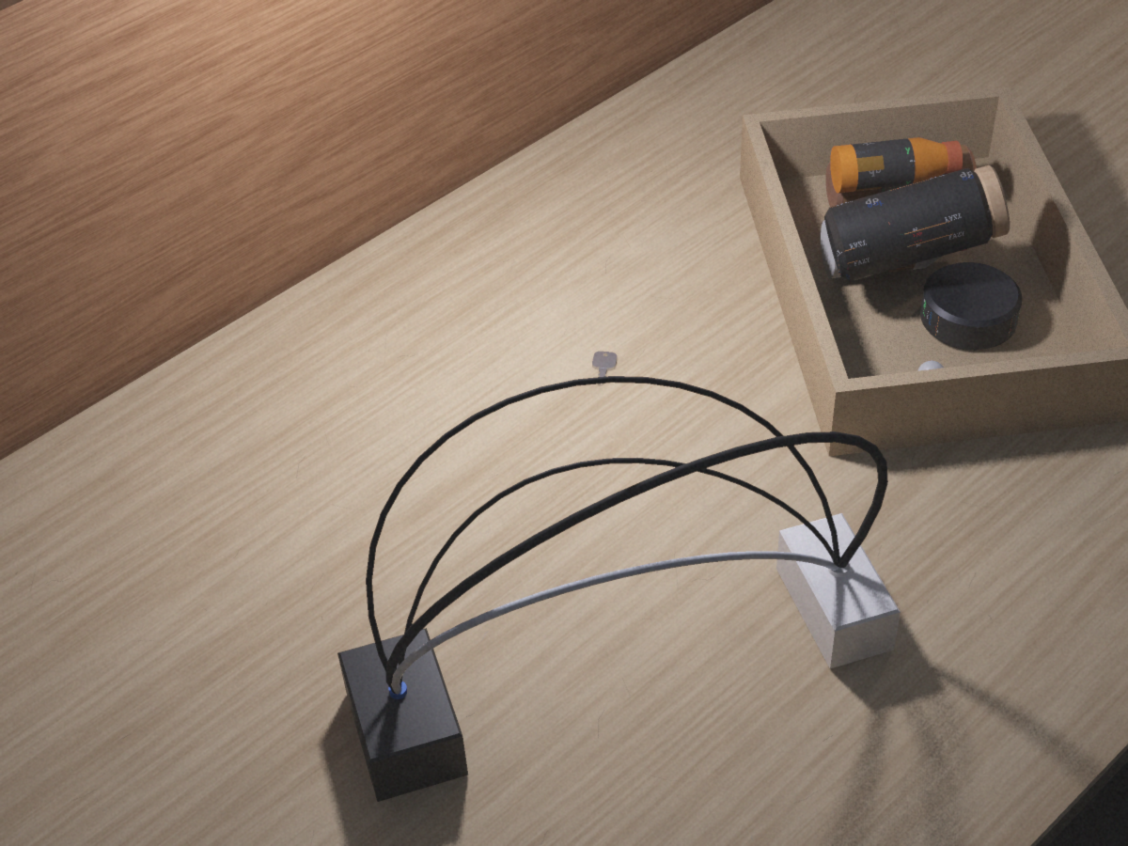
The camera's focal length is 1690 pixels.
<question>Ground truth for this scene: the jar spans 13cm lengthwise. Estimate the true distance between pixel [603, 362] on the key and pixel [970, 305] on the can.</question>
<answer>Going straight from pixel [603, 362] on the key to pixel [970, 305] on the can covers 28cm.</answer>
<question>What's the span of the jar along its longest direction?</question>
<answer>The span of the jar along its longest direction is 13cm.</answer>
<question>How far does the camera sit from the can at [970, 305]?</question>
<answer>The camera sees the can at [970, 305] at a depth of 126cm.</answer>
